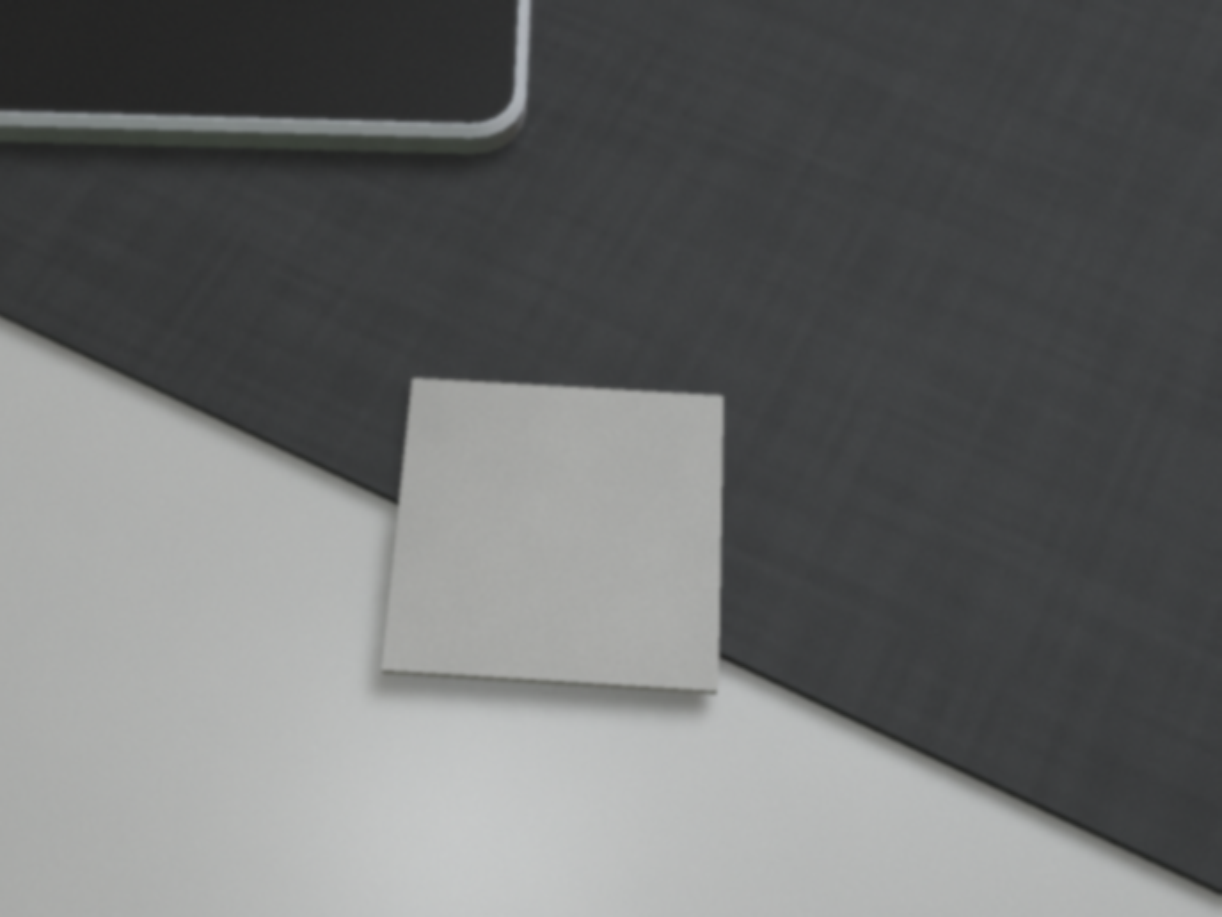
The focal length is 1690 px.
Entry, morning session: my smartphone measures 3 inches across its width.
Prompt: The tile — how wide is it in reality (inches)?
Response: 2.2 inches

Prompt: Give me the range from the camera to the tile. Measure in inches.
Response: 11.6 inches

